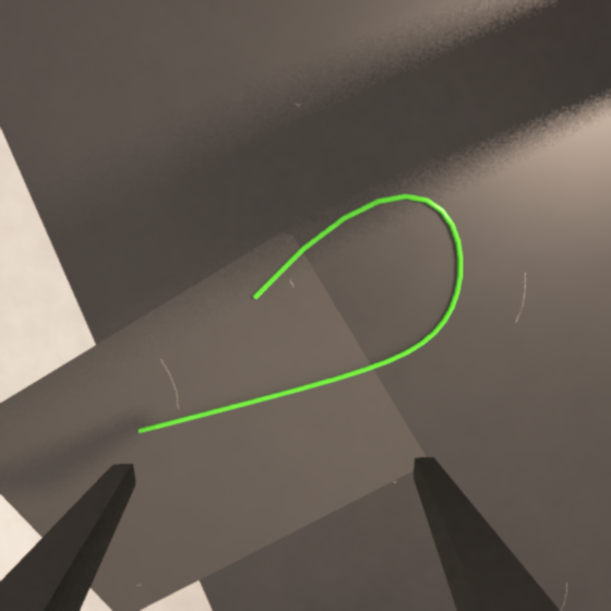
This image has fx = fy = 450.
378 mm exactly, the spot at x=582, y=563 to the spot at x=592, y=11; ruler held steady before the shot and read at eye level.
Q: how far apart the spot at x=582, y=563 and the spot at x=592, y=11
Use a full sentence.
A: The distance from the spot at x=582, y=563 to the spot at x=592, y=11 is 378 mm.
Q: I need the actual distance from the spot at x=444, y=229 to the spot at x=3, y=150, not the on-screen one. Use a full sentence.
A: The straight-line distance between the spot at x=444, y=229 and the spot at x=3, y=150 is 1041 mm.
